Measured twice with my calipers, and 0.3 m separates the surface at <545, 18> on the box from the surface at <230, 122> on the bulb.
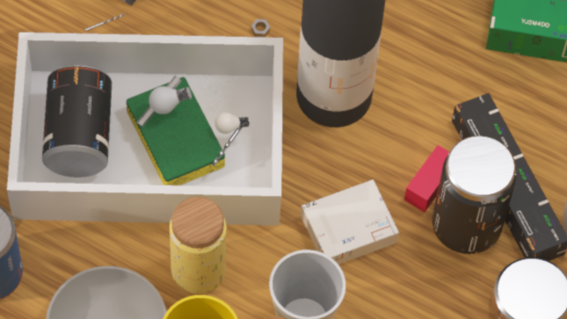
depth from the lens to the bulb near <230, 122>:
1.9 m
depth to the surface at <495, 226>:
1.8 m
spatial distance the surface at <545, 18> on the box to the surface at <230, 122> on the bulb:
0.3 m
